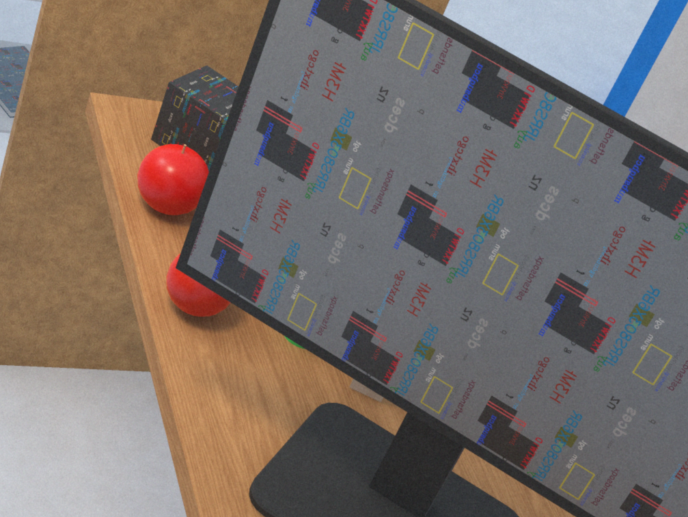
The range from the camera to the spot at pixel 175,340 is 1310mm.
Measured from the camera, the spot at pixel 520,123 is 1010mm away.
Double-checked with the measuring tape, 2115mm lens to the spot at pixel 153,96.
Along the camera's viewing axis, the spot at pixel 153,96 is 2115mm out.
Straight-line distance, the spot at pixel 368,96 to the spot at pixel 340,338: 239mm.
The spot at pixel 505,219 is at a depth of 1152mm.
